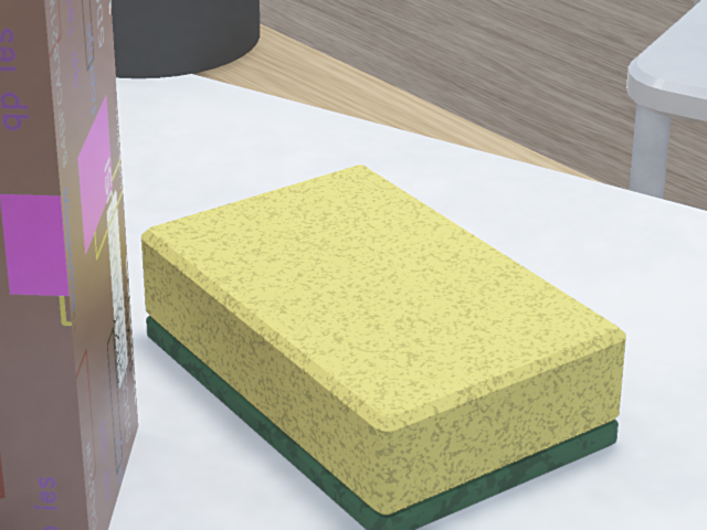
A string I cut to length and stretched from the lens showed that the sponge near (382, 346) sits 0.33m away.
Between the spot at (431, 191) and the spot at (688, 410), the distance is 0.106m.
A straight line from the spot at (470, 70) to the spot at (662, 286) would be 1.821m long.
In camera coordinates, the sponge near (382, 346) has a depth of 0.33m.
